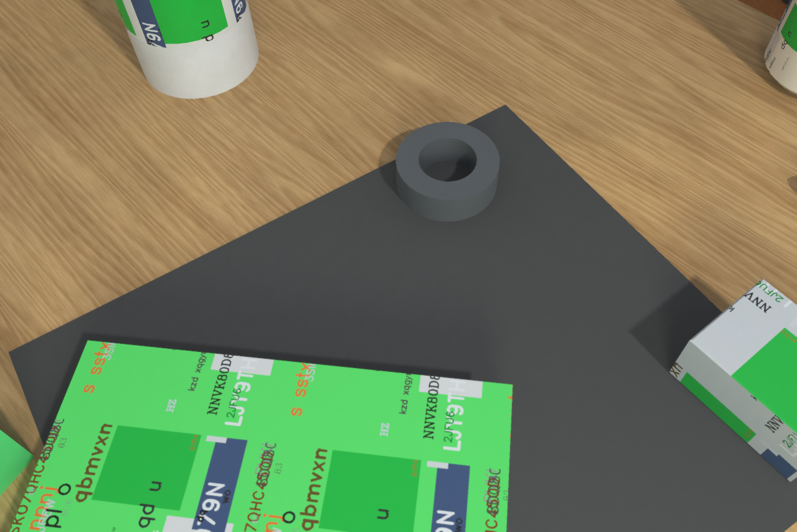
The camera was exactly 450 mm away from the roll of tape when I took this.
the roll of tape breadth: 60 mm
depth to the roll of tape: 450 mm
